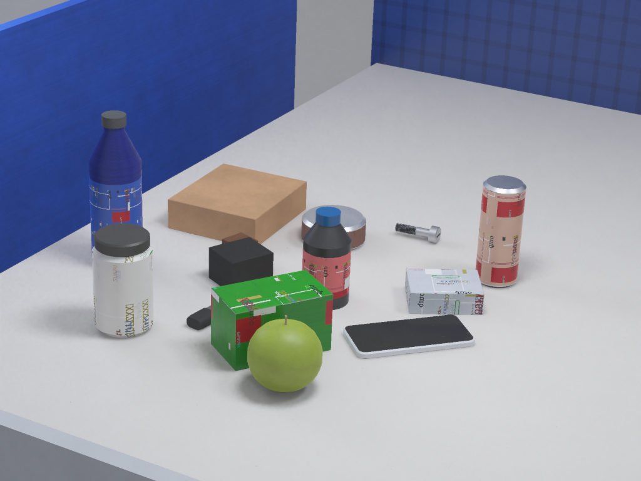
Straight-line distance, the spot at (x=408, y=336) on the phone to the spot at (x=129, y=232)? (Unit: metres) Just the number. 0.34
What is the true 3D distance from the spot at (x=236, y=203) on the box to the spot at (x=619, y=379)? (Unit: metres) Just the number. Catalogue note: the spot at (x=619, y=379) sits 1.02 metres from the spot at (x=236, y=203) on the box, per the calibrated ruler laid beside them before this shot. 1.02
